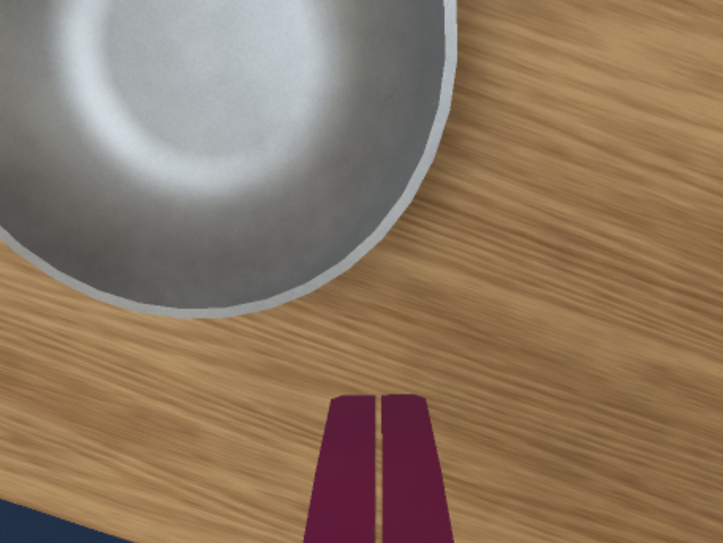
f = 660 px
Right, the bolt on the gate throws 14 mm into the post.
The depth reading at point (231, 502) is 249 mm.
